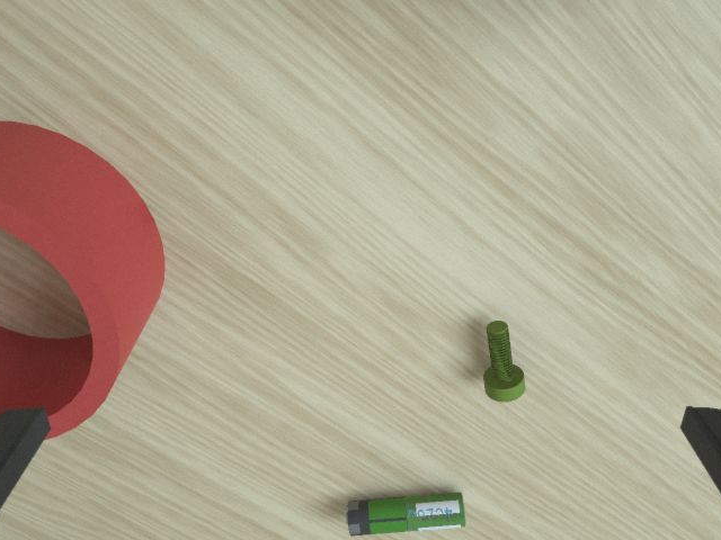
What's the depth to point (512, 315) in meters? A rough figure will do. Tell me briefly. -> Roughly 0.24 m.
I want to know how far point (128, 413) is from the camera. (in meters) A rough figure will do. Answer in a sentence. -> I'd estimate 0.27 m.
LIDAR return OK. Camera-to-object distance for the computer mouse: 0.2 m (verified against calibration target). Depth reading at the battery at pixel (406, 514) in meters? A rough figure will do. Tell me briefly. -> 0.28 m, roughly.
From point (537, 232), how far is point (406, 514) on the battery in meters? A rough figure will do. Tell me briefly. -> 0.13 m
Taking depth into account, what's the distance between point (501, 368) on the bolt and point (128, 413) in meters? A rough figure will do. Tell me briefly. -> roughly 0.15 m
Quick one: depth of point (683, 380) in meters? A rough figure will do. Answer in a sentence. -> It's 0.25 m away.
